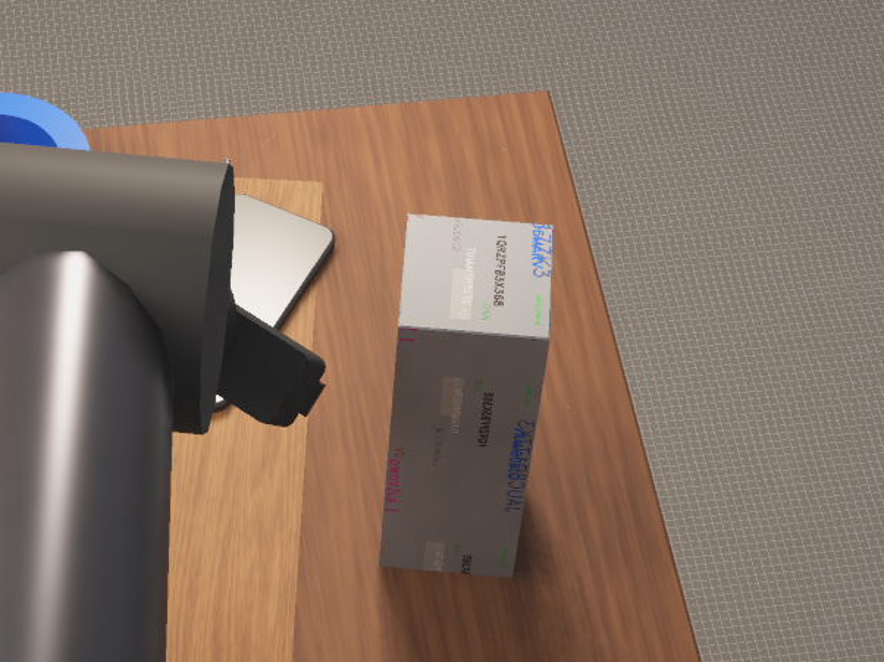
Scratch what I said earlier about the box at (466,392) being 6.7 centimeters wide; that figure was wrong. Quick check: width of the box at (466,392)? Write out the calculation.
Depth ~ 119.5 cm
Edge pixels: (394, 390), (539, 402)
Size in pixels = sqrt((539 - 394)**2 + (402 - 390)**2) = 145 px
Focal length ~ 2510 px
Real size = depth * size in pixels / focal length = 119.5 * 145 / 2510 = 6.9 cm
